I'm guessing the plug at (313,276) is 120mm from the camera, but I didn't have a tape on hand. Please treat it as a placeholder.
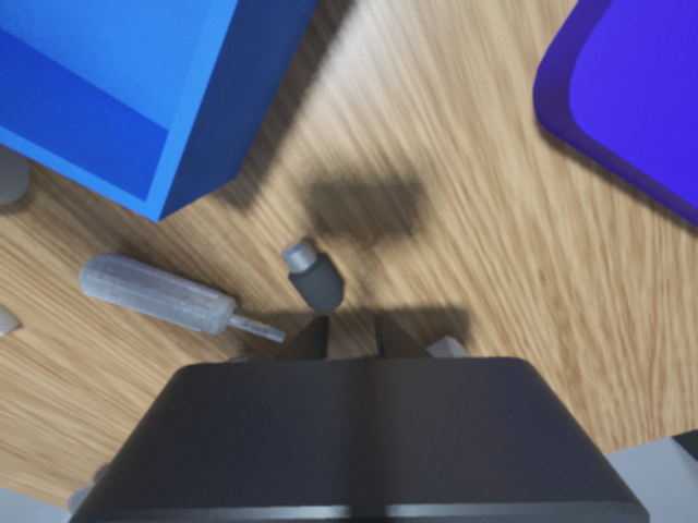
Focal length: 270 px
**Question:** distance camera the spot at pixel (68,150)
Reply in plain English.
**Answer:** Measured from the camera, the spot at pixel (68,150) is 67mm away.

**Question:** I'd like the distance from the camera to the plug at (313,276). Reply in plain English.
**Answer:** The camera sees the plug at (313,276) at a depth of 126mm.

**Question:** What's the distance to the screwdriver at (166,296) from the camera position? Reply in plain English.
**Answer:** In camera coordinates, the screwdriver at (166,296) has a depth of 131mm.

